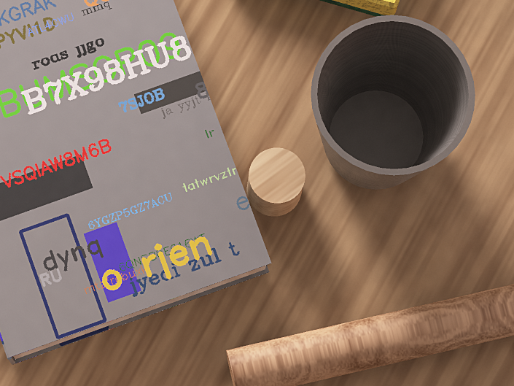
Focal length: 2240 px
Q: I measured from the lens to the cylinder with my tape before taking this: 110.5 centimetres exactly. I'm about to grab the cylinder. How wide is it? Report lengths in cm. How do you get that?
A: Distance = 110.5 cm, as given
Opposite edges: (248, 177), (302, 186)
Size in pixels = sqrt((302 - 248)^2 + (186 - 177)^2) = 55 px
Real size = distance * size in pixels / focal length = 110.5 * 55 / 2240 = 2.7 cm
